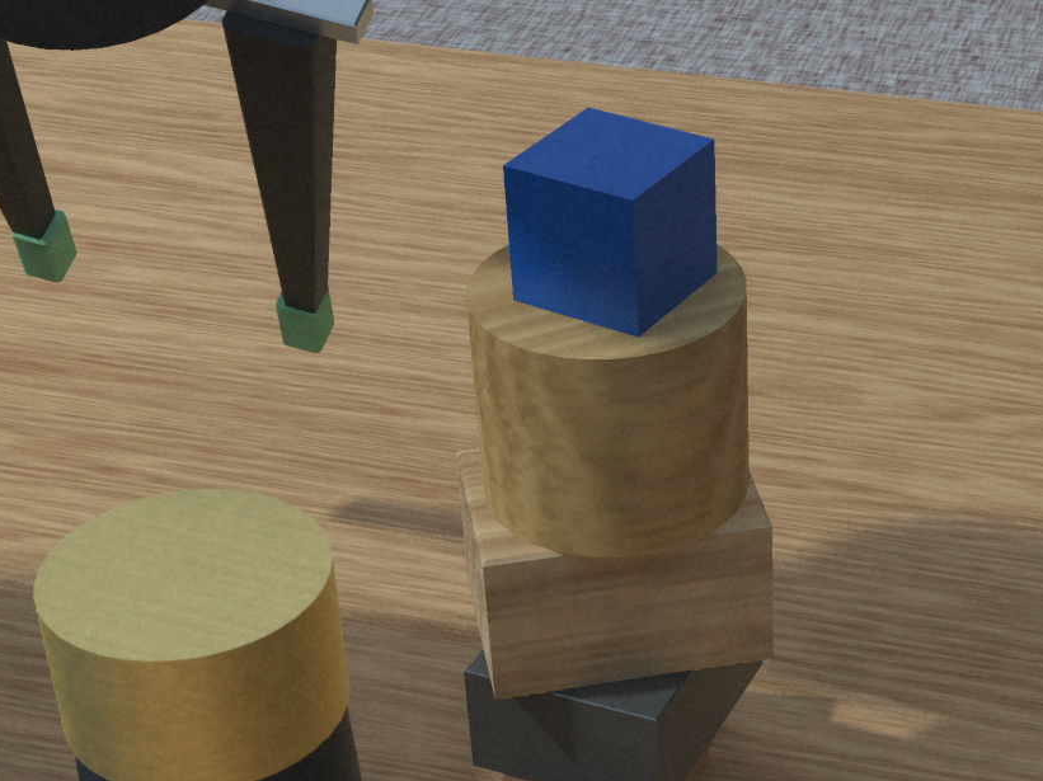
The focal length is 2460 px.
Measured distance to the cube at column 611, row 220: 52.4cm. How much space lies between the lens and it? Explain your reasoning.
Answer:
Depth = 52.4 cm, as given
No estimate is needed, so the answer is 52.4 cm.
